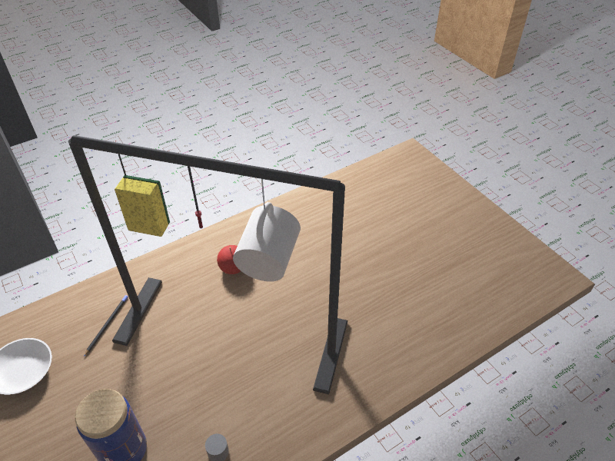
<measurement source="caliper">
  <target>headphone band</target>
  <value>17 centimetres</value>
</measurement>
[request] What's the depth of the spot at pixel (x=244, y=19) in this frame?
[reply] 350 centimetres
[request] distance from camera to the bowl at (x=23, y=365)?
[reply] 106.9 centimetres
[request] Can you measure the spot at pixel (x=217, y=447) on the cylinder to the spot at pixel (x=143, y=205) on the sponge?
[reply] 41.2 centimetres
